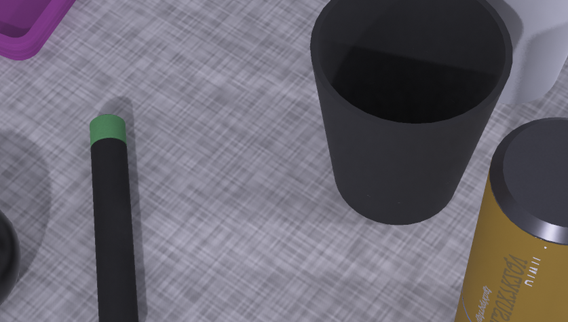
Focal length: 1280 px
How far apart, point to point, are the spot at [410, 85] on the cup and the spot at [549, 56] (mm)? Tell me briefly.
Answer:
Approximately 65 mm.
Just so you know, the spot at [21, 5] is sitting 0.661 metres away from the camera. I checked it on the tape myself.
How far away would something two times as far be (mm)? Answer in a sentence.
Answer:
It works out to 1322 mm.
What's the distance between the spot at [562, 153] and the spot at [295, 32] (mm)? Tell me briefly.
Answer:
233 mm
